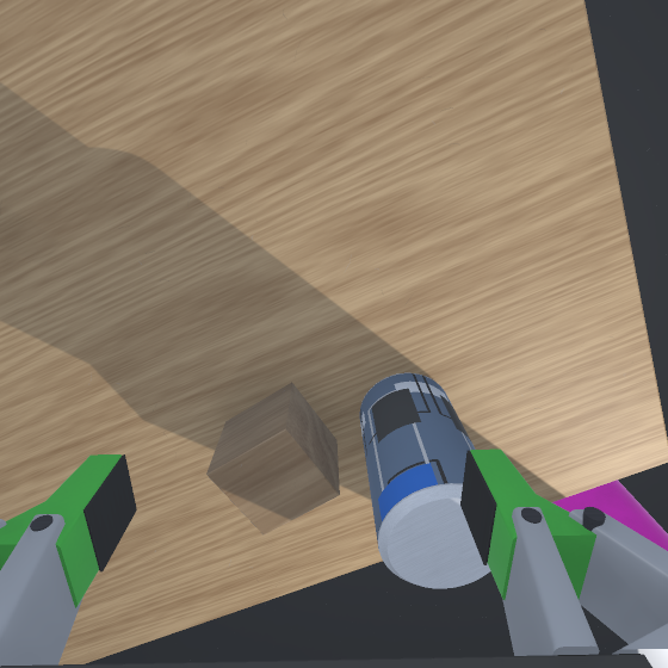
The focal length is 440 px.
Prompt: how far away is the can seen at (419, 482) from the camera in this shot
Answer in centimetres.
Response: 20.7 cm

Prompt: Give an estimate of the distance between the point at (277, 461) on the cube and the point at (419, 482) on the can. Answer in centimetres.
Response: 9.5 cm

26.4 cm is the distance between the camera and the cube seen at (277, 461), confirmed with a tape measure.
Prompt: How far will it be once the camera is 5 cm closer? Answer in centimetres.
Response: 21.4 cm

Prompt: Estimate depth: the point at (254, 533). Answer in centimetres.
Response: 36.3 cm

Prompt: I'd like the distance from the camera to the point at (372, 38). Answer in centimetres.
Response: 23.5 cm

